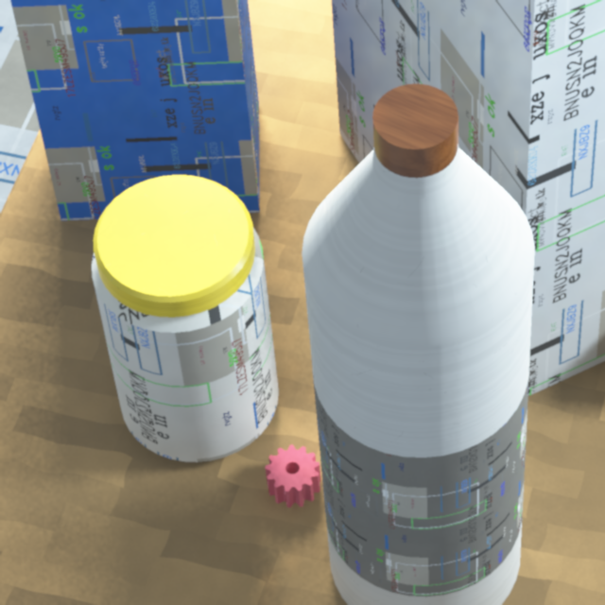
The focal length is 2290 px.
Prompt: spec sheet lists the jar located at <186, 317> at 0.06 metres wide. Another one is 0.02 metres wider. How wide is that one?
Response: 0.08 metres.

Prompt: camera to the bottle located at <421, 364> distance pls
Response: About 0.691 metres.

